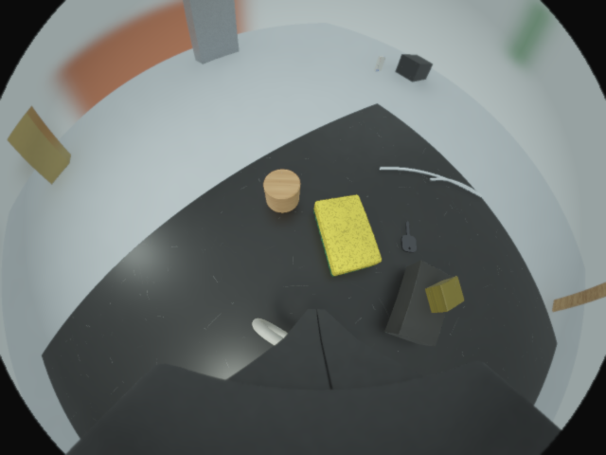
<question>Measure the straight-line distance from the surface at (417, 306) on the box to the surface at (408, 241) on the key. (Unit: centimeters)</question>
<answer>Roughly 10.2 cm.</answer>
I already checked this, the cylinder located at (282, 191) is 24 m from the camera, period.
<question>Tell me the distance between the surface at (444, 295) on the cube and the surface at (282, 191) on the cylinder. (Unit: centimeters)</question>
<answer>Roughly 22.1 cm.</answer>
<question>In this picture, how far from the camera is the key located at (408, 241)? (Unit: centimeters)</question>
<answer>Roughly 26.6 cm.</answer>
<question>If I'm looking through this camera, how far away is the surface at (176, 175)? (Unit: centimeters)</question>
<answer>Roughly 120.2 cm.</answer>
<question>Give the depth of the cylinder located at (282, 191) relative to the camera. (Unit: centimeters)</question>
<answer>Roughly 24.4 cm. The 24 m figure must have the wrong number or unit.</answer>
